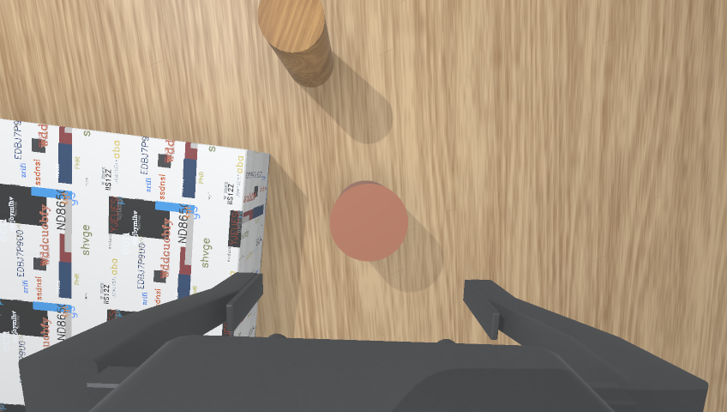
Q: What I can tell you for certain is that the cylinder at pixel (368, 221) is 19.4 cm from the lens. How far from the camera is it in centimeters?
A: That's 19.4 cm.
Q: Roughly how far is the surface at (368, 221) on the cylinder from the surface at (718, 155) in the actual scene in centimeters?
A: I get 31.7 cm.
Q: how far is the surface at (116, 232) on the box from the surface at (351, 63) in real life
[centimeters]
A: It comes to 20.7 cm.
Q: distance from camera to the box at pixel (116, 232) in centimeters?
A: Depth: 19.3 cm.
